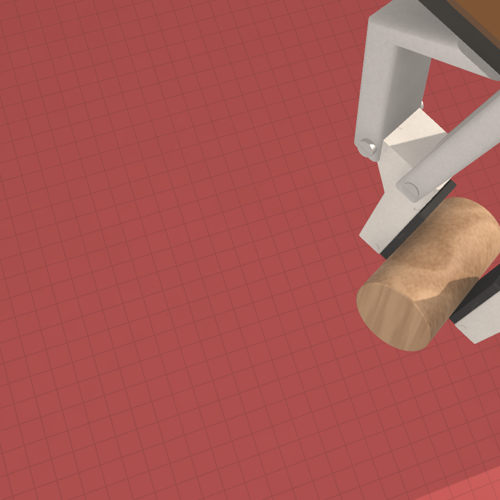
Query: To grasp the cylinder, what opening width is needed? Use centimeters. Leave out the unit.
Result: 2.2
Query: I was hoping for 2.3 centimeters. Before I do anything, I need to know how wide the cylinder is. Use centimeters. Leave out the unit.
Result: 2.2
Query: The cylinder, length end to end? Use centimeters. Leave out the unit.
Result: 4.8
